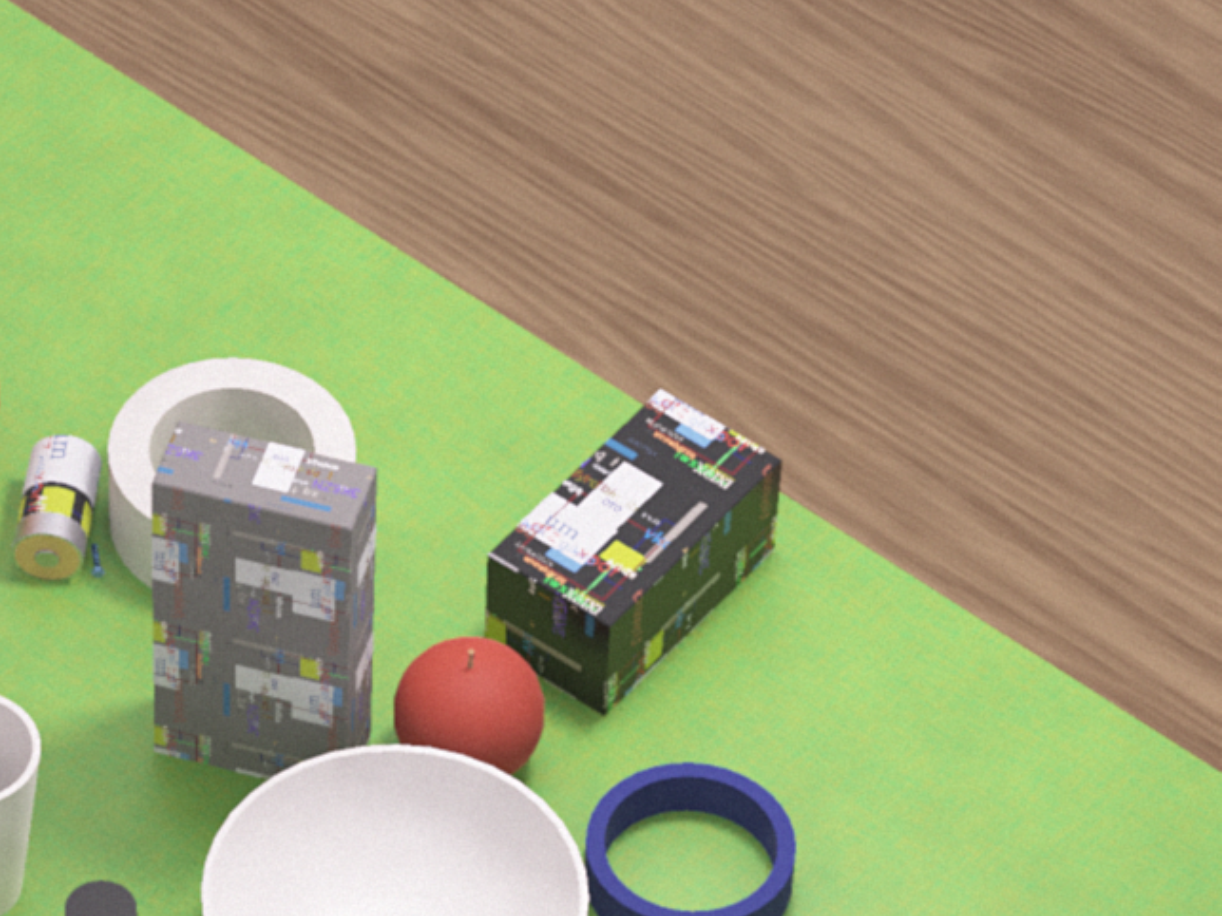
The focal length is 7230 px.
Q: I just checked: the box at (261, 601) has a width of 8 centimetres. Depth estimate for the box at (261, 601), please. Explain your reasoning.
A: Physical size = 8.0 cm (given)
Edge pixels: (152, 598), (374, 604)
Apparent size = √((374 − 152)² + (604 − 598)²) = 222 px
Depth = focal length × physical size ÷ apparent size = 7230 × 8.0 ÷ 222 = 260.5 cm
